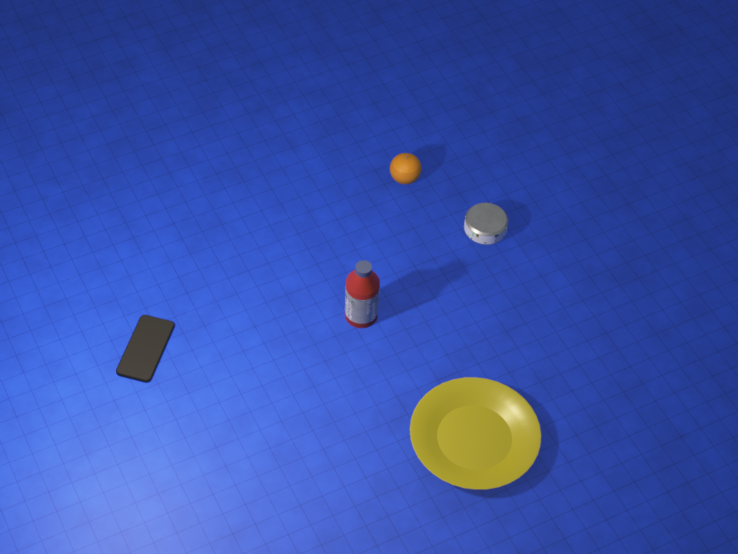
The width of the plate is 0.23 meters.
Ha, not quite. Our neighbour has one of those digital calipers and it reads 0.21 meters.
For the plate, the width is 0.21 meters.
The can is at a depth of 2.72 meters.
